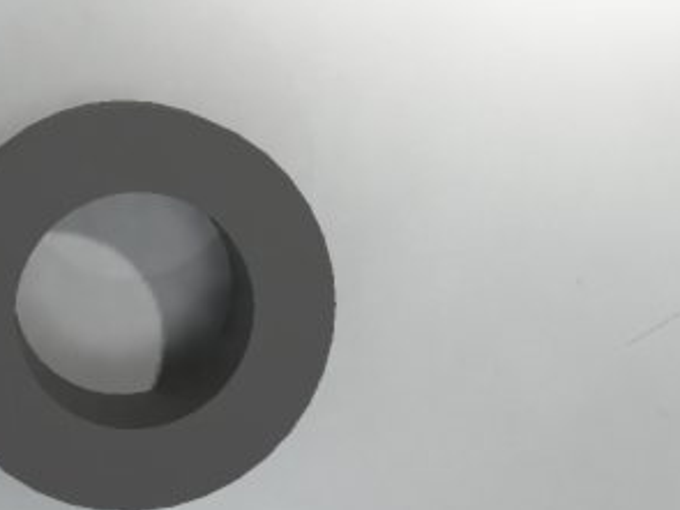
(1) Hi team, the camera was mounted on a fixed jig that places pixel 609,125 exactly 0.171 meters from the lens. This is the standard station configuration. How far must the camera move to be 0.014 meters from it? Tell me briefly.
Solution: That would be 0.157 meters.
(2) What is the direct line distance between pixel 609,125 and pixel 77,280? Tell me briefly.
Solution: Straight-line distance, pixel 609,125 to pixel 77,280: 0.065 meters.
